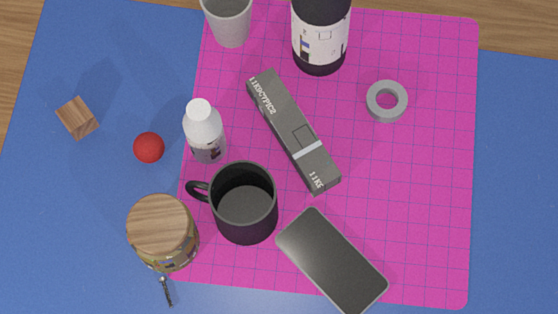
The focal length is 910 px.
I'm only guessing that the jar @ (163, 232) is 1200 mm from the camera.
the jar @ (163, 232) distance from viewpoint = 1098 mm
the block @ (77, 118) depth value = 1218 mm
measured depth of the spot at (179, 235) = 1096 mm
